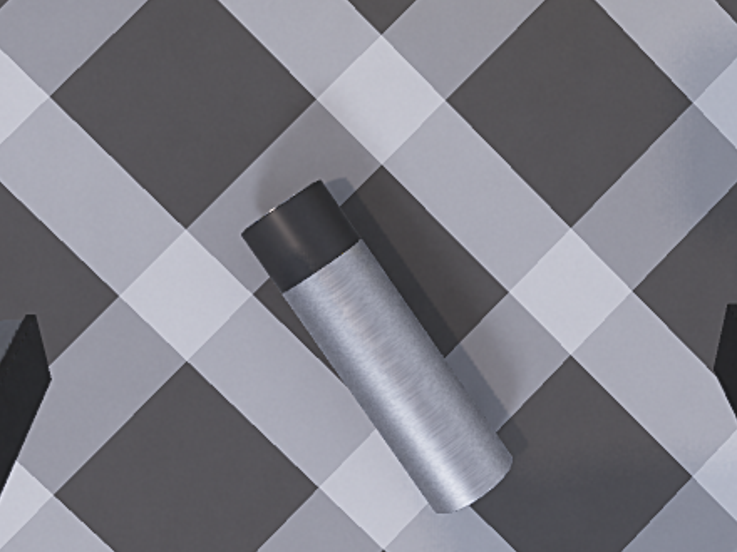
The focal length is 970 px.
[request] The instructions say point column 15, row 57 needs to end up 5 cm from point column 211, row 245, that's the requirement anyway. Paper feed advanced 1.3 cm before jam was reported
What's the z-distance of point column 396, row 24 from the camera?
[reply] Around 19.1 cm.
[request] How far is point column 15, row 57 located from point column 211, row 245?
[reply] Around 5.2 cm.
